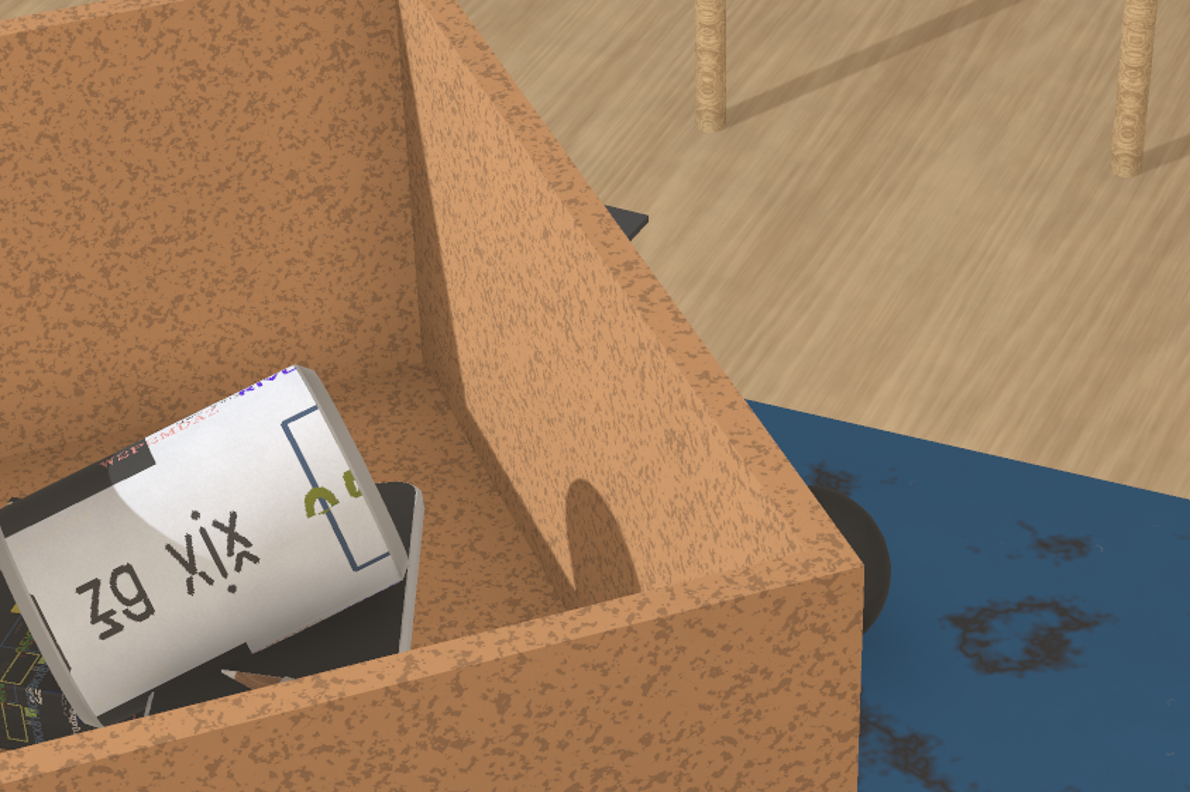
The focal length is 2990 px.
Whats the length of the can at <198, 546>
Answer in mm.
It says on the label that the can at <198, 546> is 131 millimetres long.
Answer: 131 millimetres.
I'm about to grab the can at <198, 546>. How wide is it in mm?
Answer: About 87 millimetres.
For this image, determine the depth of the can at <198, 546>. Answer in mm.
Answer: About 1050 millimetres.
